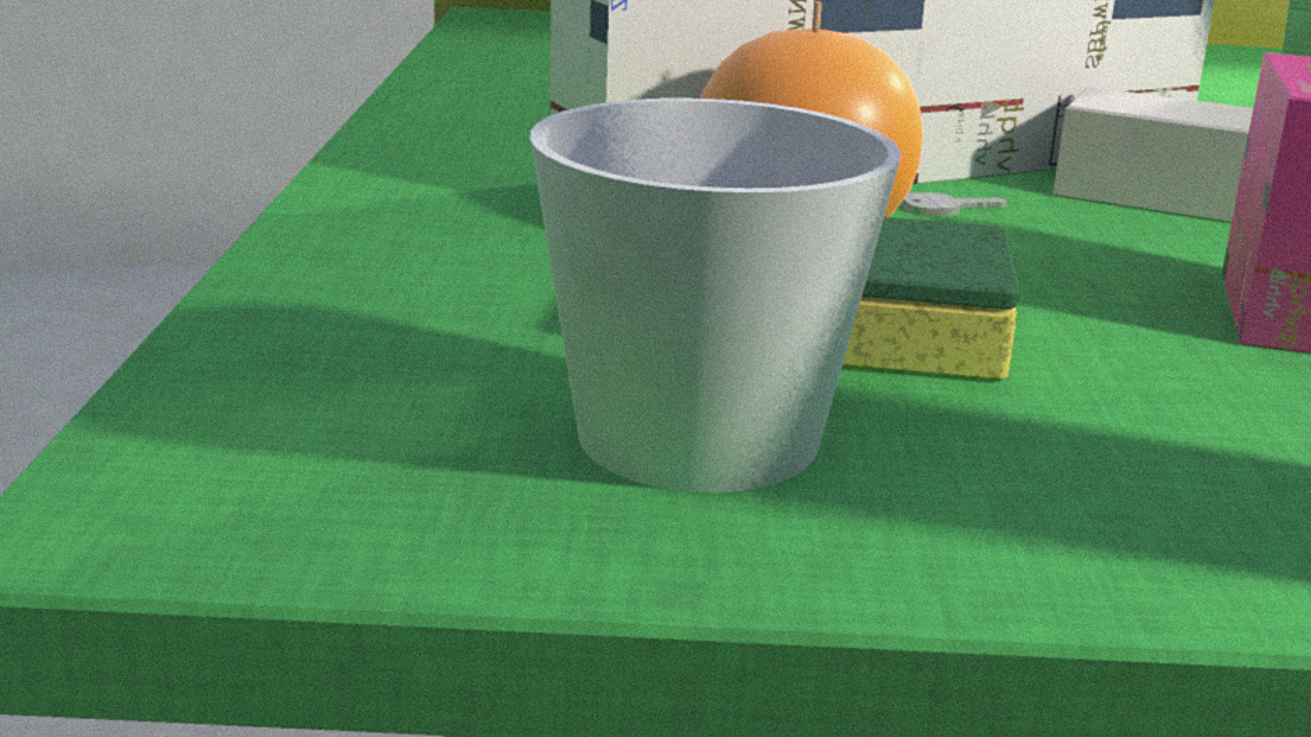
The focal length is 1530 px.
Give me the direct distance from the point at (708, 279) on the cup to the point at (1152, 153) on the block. approx. 13 inches
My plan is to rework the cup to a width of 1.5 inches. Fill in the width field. approx. 2.8 inches
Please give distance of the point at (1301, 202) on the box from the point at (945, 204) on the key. approx. 6.4 inches
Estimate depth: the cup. approx. 13.3 inches
